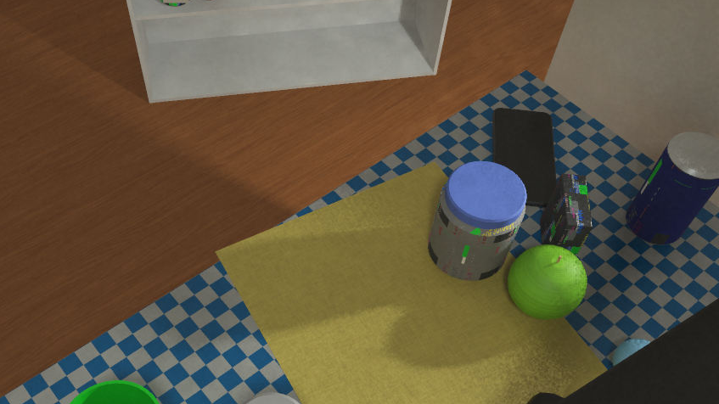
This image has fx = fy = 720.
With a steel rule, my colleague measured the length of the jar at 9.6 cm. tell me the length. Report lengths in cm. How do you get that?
Real span = 9.6 cm (from the question)
Answer: 9.6 cm
